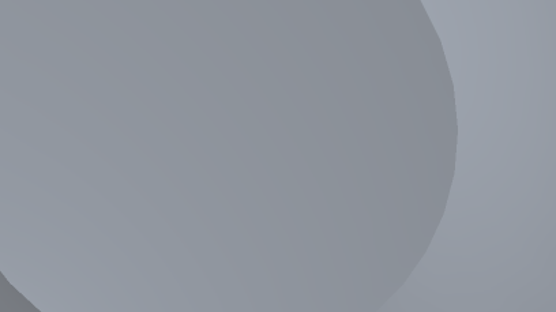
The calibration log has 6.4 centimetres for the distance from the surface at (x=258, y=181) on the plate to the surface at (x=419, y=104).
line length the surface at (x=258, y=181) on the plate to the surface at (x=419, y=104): 6.4 centimetres
